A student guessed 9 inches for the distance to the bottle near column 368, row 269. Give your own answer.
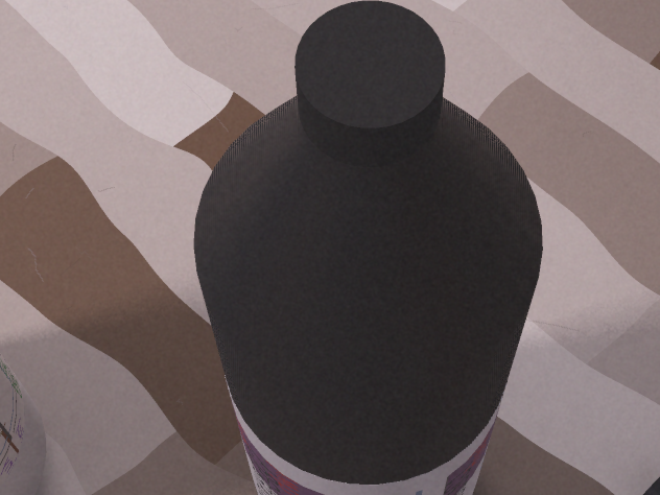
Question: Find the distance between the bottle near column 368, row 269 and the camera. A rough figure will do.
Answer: roughly 12 inches

